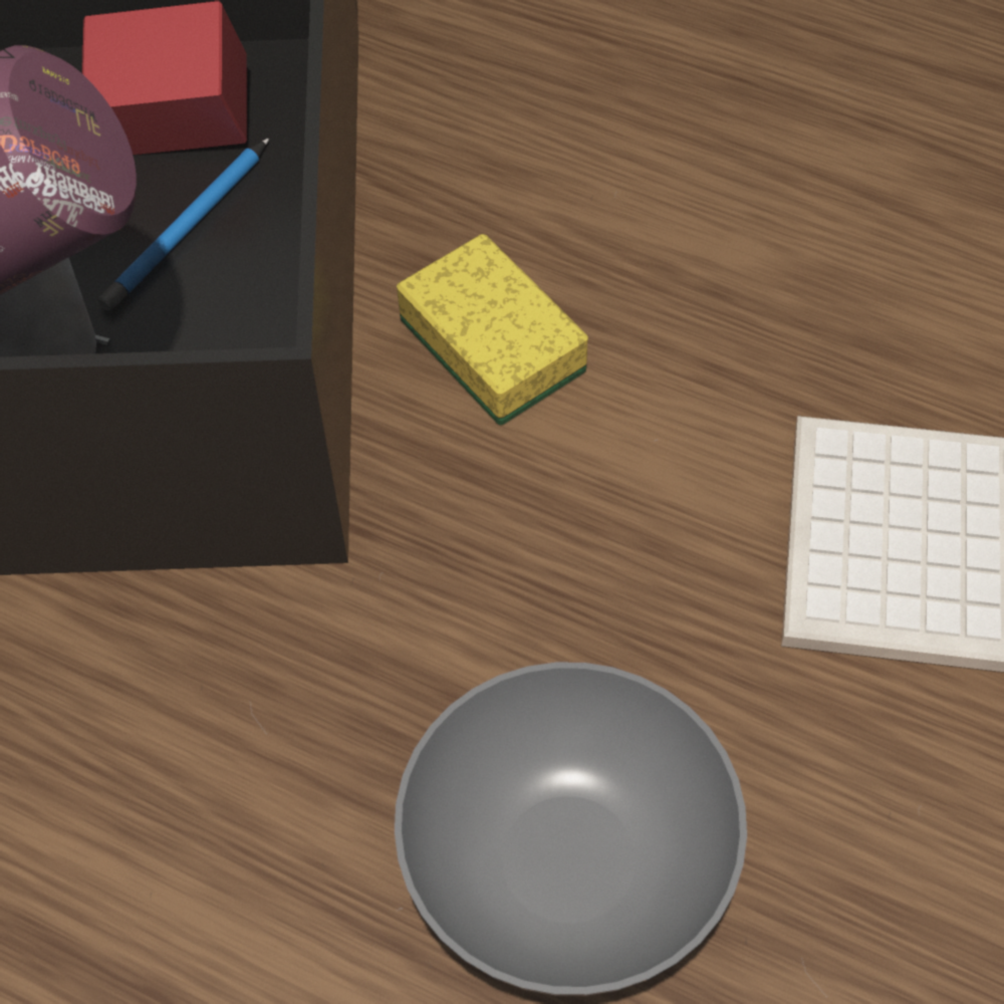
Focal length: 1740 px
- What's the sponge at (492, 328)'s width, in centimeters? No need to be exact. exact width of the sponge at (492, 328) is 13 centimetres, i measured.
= 13
